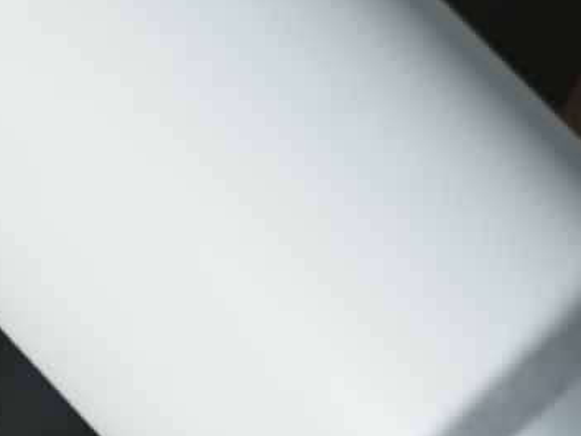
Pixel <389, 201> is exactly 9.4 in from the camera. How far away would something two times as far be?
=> 18.8 in
